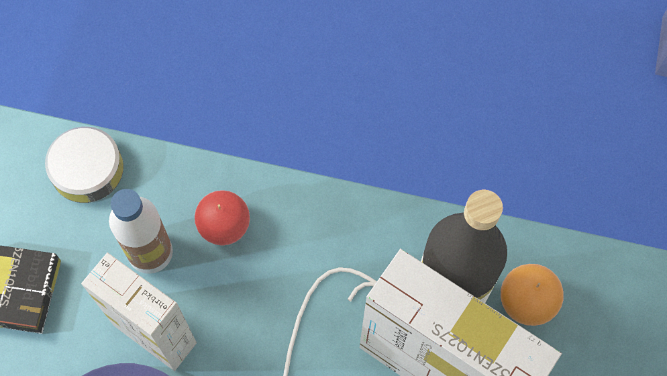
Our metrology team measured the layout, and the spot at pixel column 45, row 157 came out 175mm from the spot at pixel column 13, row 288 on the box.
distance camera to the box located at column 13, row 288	1240mm
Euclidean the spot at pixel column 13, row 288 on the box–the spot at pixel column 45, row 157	175mm
